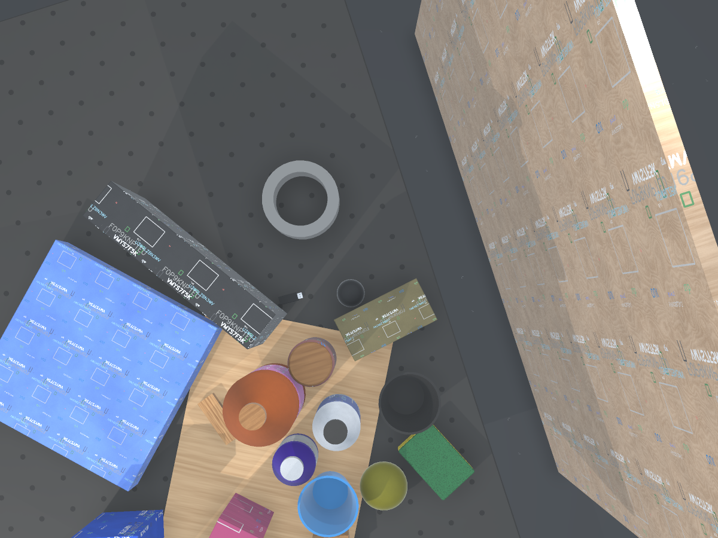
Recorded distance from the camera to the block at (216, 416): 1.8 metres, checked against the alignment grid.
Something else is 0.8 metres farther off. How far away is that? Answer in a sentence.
Going by the figure you gave, it's 2.6 metres.
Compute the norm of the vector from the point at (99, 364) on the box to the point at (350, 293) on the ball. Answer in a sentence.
I get 0.46 metres.
